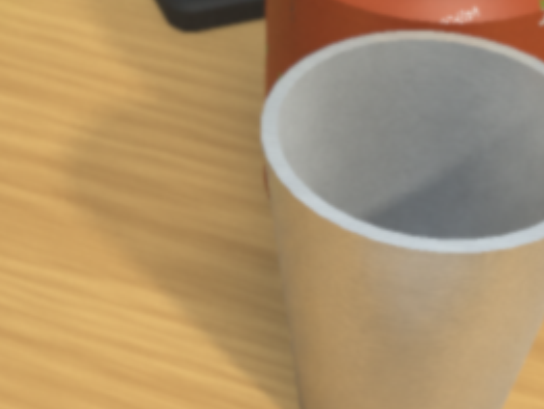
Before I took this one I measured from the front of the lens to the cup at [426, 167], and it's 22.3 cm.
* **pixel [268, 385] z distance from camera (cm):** 24
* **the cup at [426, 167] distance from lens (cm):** 22.3
